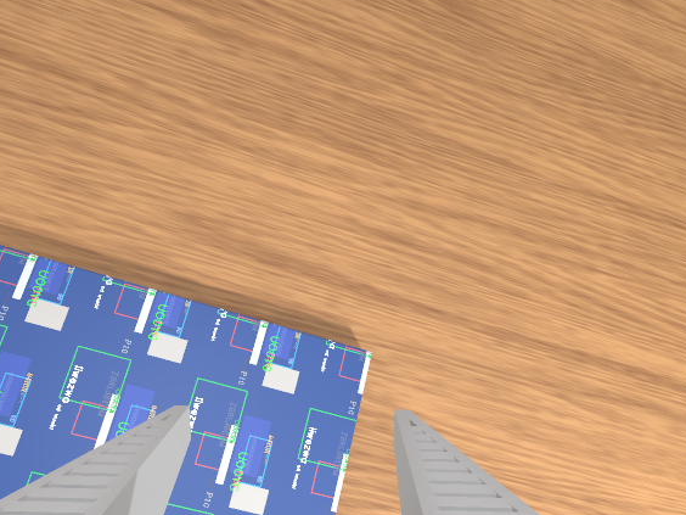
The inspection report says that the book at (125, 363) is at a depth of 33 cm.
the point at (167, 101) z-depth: 39 cm
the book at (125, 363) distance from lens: 33 cm
